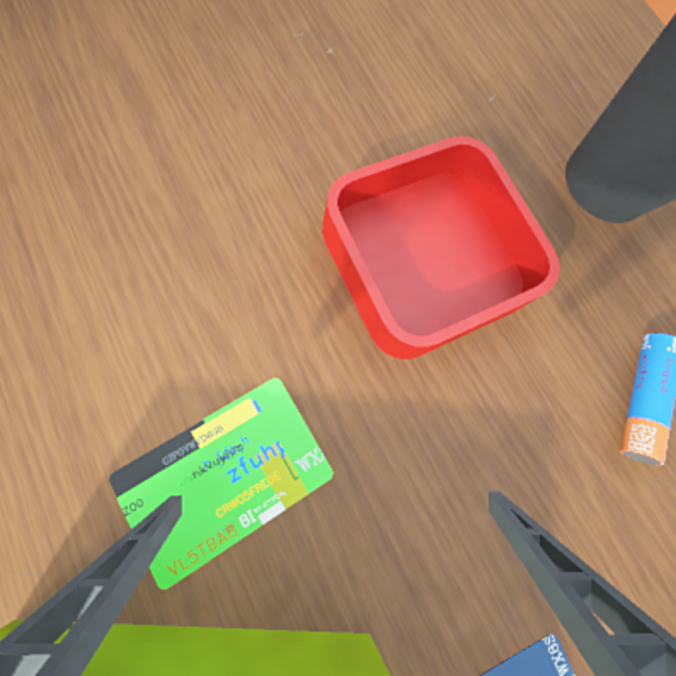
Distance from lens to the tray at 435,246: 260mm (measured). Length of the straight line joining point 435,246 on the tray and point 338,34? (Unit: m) 0.156 metres
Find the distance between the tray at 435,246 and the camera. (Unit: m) 0.26 metres.
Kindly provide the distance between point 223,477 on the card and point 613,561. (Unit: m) 0.188 metres
